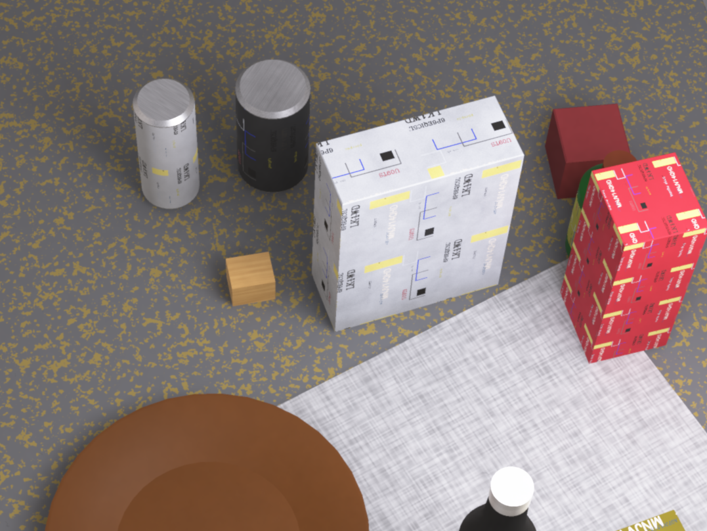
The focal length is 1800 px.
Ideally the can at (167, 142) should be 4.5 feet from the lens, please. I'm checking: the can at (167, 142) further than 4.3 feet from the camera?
Yes.

